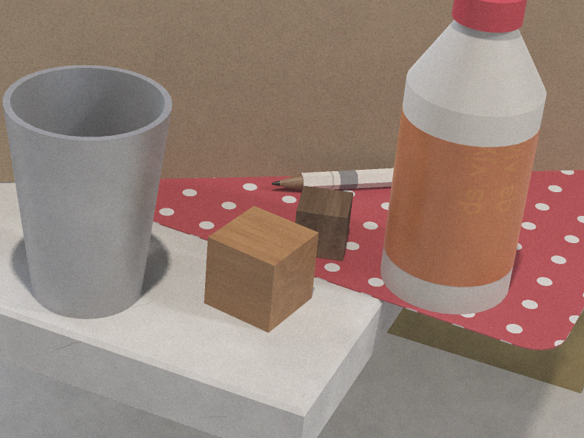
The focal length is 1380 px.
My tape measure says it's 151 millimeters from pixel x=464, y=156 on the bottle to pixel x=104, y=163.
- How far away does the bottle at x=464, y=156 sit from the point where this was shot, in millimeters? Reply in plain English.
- The camera is 582 millimeters from the bottle at x=464, y=156.
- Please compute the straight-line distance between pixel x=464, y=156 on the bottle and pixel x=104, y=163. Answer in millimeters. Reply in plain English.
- I get 151 millimeters.
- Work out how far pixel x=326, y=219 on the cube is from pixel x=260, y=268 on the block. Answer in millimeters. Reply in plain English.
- 66 millimeters
